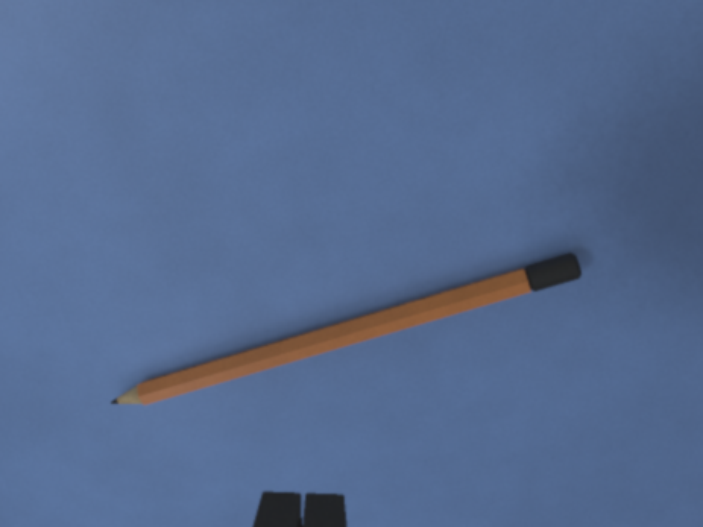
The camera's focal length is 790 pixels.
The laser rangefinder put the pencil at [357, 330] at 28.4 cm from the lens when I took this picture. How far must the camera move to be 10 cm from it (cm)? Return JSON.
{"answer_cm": 18.4}

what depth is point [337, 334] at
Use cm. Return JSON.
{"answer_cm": 28.6}

